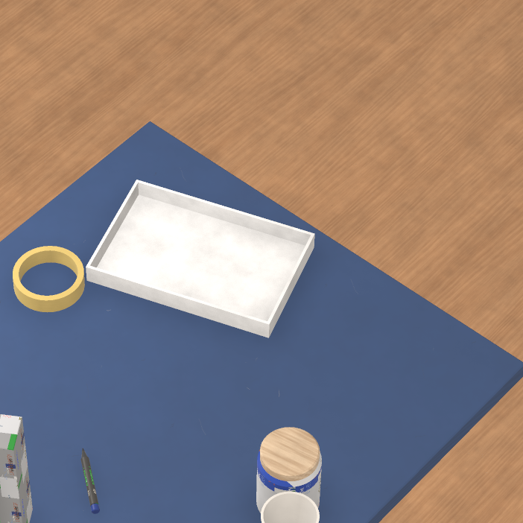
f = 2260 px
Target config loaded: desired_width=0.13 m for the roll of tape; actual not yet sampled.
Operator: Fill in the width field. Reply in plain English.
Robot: The roll of tape measures 0.09 m across.
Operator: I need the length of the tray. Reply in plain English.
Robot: Along its longest axis, the tray measures 0.27 m.
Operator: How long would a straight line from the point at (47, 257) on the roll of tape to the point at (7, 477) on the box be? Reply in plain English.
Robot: The distance from the point at (47, 257) on the roll of tape to the point at (7, 477) on the box is 0.45 m.
